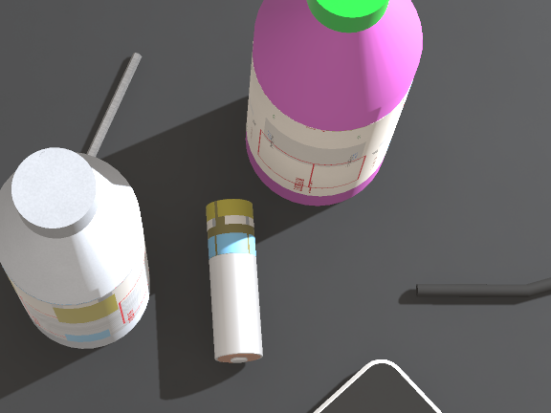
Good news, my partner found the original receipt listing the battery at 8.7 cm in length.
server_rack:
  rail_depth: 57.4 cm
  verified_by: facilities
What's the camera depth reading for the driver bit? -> 79.9 cm.
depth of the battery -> 75 cm.
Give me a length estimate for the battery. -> 8.7 cm.
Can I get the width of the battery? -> 2.4 cm.
